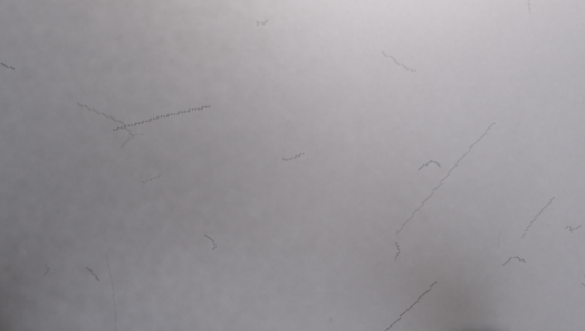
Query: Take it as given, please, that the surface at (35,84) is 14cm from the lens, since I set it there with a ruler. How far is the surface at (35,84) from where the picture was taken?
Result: 14cm
